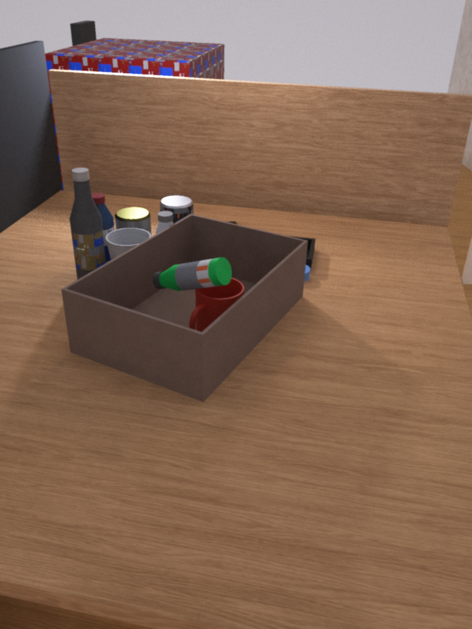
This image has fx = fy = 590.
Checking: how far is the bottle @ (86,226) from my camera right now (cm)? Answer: 111.6 cm
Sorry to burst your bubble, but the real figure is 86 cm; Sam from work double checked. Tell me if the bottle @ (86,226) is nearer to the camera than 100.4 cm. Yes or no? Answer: Yes
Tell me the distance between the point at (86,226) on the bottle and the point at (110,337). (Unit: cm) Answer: 22.6 cm
